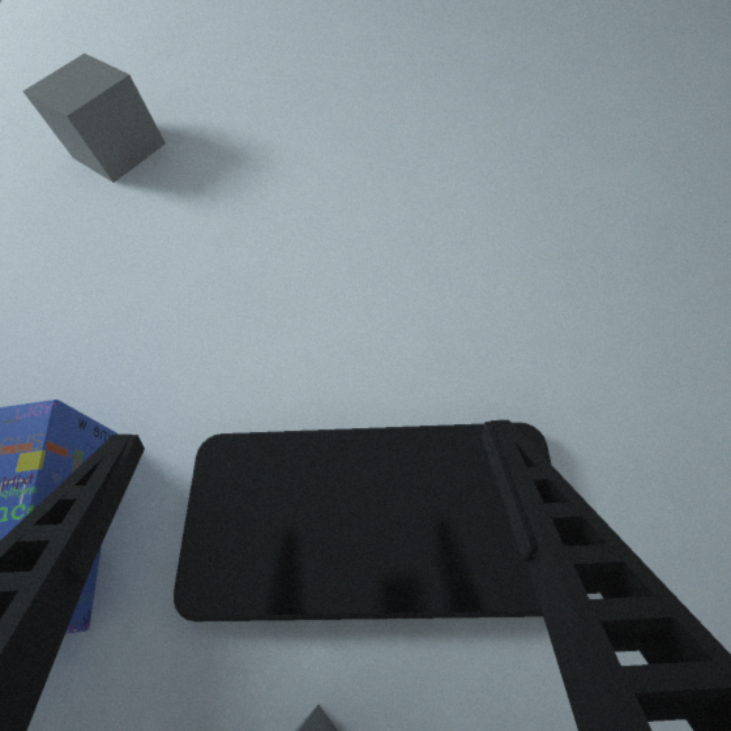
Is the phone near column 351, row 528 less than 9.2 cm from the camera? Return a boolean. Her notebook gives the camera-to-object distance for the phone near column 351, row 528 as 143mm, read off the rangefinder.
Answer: False.
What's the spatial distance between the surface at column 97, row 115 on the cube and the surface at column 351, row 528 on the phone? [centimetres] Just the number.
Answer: 22.7
